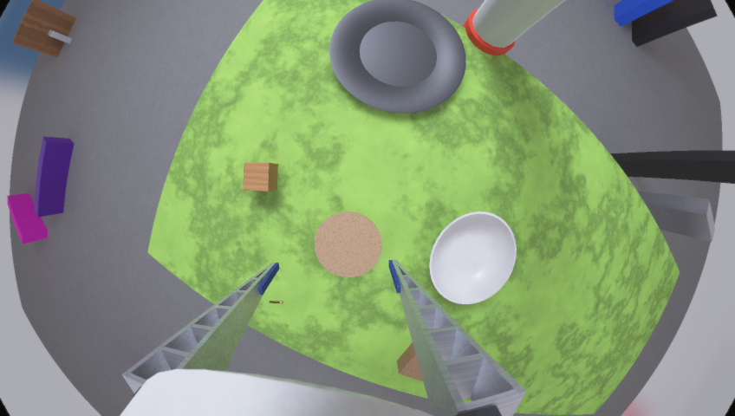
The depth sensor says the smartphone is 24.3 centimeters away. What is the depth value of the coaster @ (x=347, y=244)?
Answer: 37 centimeters
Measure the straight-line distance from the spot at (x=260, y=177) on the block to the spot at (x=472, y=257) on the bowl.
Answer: 33.5 centimeters
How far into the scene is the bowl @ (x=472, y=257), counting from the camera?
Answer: 37.6 centimeters
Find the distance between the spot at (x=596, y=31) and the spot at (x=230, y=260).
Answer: 217.9 centimeters
